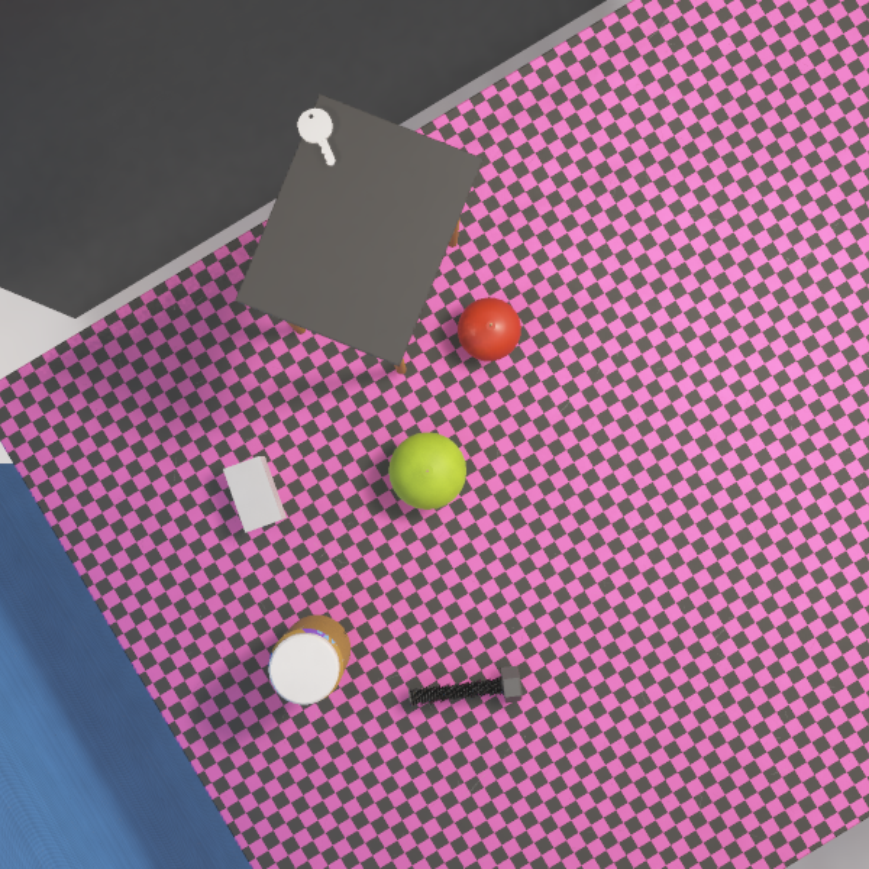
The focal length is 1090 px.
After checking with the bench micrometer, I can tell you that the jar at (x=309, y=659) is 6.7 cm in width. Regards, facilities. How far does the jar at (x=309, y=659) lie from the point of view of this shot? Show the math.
Real size ≈ 6.7 cm, as given
Opposite edges: (285, 635), (336, 686)
Apparent size = √((336 − 285)² + (686 − 635)²) = 72 px
Distance from the camera = focal length × real size ÷ apparent size = 1090 × 6.7 ÷ 72 = 101.4 cm
